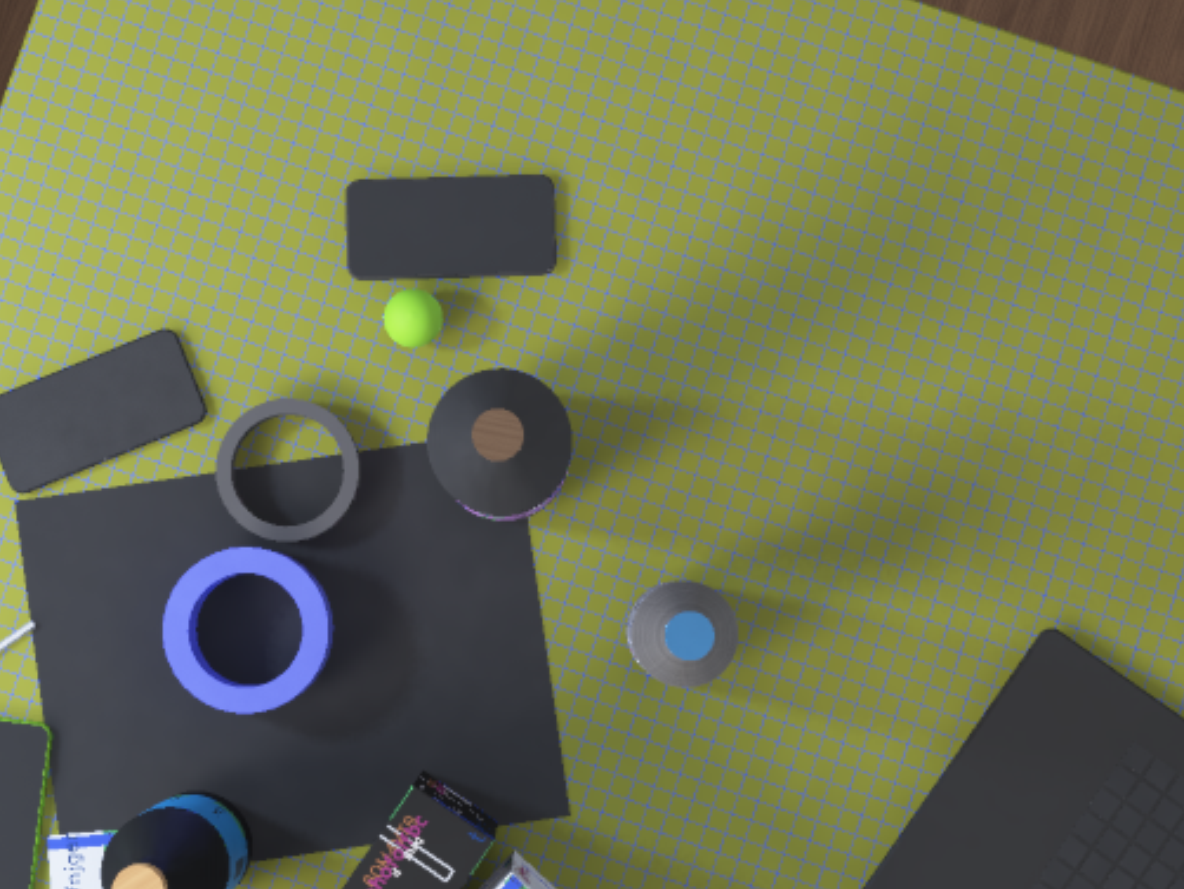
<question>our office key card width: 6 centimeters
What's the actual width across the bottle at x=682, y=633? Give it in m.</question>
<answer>around 0.07 m</answer>
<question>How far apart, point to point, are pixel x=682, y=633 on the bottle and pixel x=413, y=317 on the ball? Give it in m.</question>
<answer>around 0.32 m</answer>
